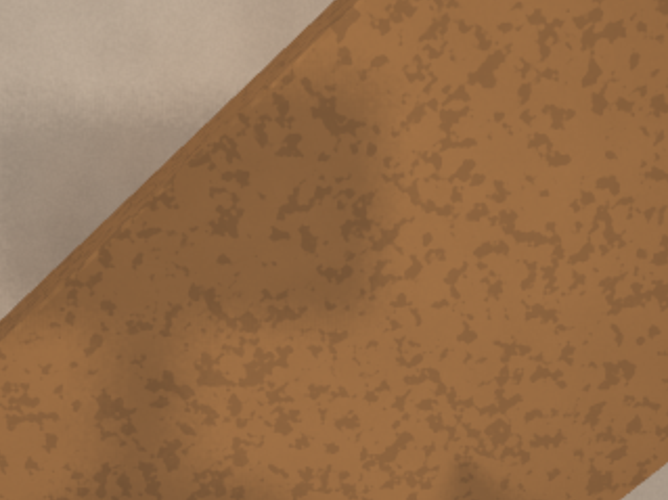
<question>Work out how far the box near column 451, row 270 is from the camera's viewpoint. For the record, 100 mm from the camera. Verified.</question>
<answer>In camera coordinates, the box near column 451, row 270 has a depth of 100 mm.</answer>
